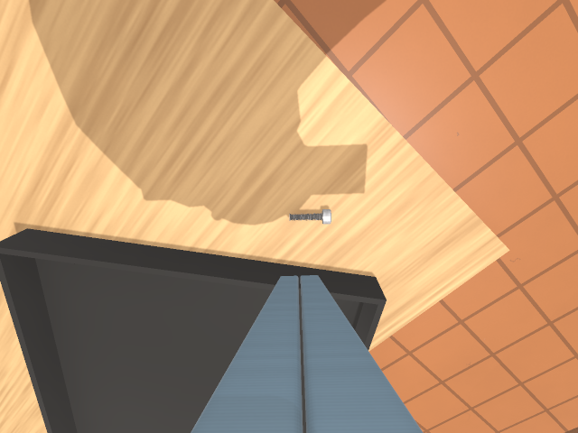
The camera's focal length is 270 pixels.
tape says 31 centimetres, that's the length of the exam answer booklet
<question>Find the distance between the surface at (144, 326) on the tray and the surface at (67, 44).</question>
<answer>15 centimetres.</answer>
